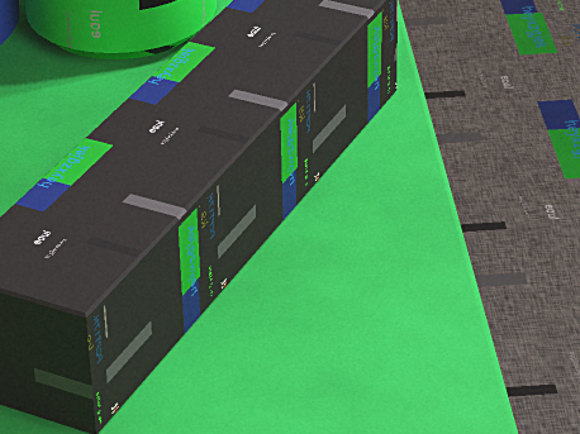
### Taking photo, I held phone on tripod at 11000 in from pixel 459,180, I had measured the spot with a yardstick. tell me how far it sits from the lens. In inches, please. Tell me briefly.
That 11000 in doesn't fit this picture. I'd estimate 85.1 in.

